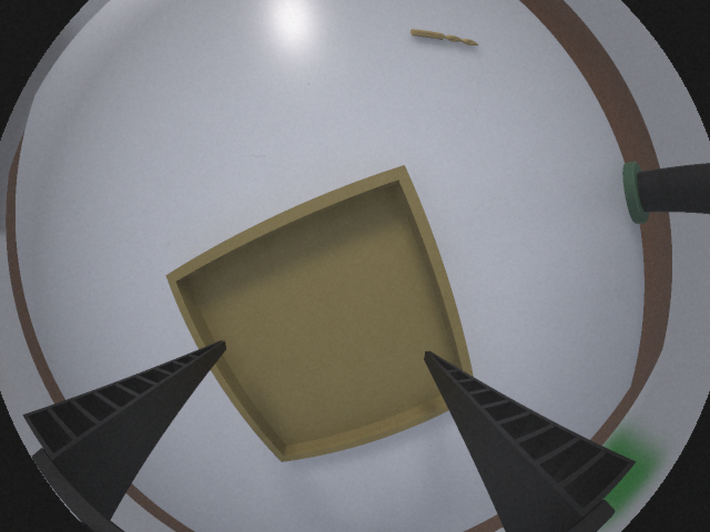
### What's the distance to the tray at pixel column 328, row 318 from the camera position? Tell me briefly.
Depth: 5.3 in.

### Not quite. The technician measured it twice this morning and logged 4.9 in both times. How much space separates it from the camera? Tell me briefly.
It's 4.9 in away.

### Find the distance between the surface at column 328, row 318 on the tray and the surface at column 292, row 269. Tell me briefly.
1.3 in

